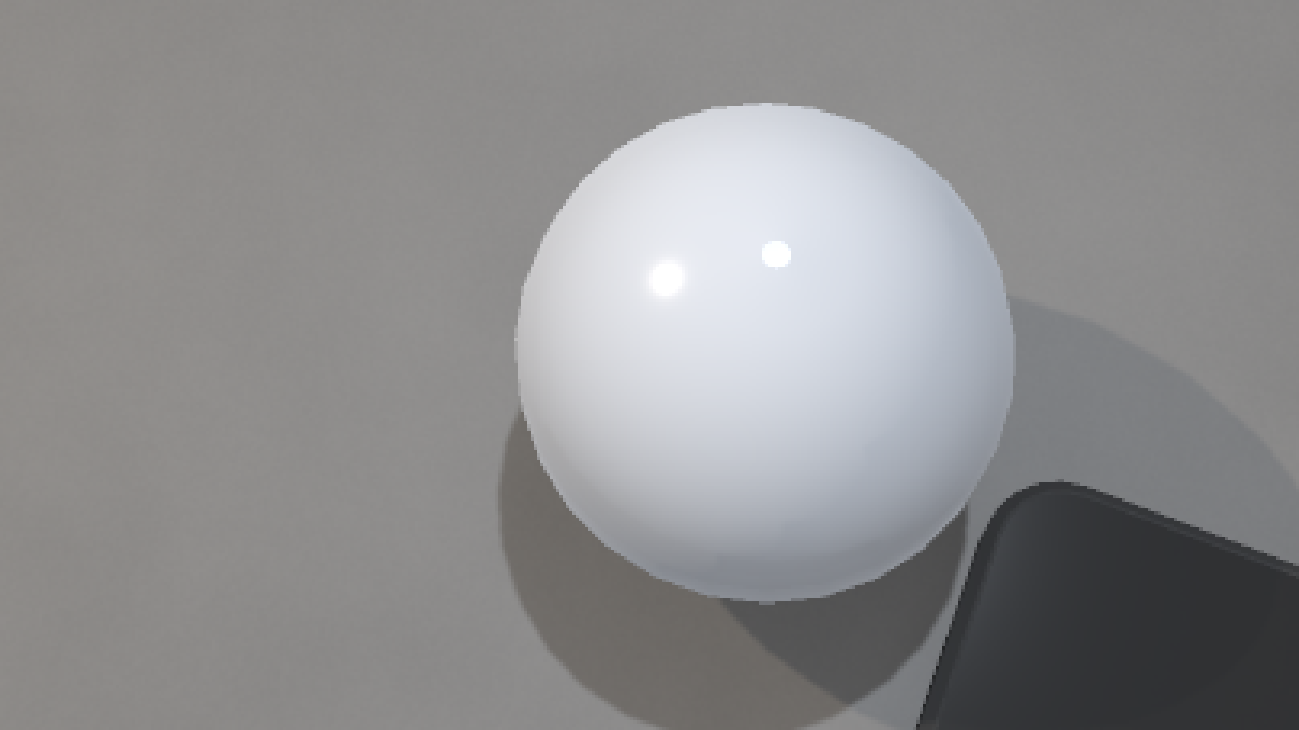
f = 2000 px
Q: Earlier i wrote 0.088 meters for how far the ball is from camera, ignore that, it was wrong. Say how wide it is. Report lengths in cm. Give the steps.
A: Distance ≈ 21.7 cm
Opposite edges: (542, 242), (984, 463)
Apparent size = √((984 - 542)² + (463 - 242)²) = 494 px
Physical size = distance × apparent size / focal length = 21.7 × 494 / 2000 = 5.4 cm
